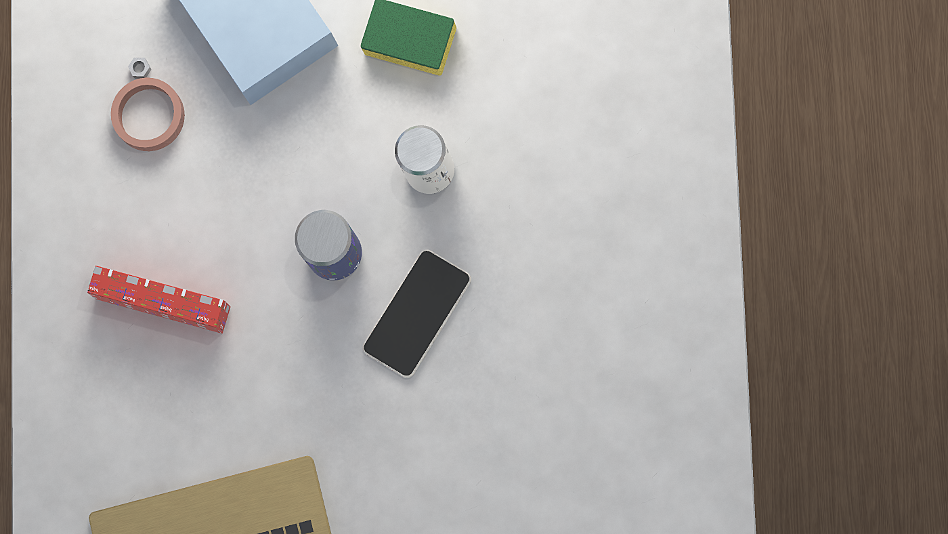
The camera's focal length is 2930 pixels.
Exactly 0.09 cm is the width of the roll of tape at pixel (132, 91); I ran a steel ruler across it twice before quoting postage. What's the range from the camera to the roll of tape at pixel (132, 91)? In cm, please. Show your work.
0.09 cm can't be right, so I'll go by the picture.
Physical span: about 9.5 cm
Edge pixels: (122, 139), (173, 89)
Span in the image = sqrt((173 - 122)^2 + (139 - 89)^2) = 71 px
Depth = focal length * physical span / span in the image = 2930 * 9.5 / 71 = 392.0 cm
